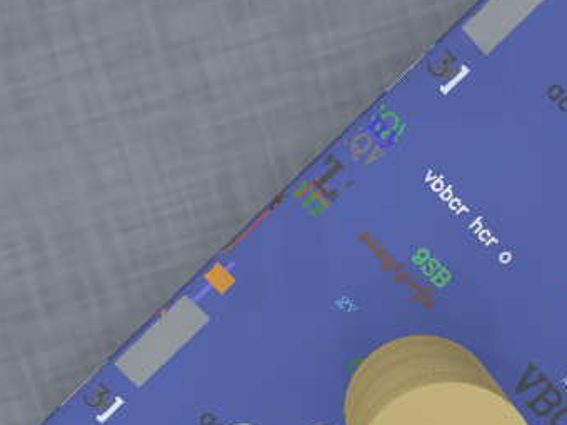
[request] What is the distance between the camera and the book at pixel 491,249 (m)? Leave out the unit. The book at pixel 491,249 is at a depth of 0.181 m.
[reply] 0.181
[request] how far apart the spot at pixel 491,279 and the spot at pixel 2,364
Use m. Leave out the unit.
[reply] 0.128
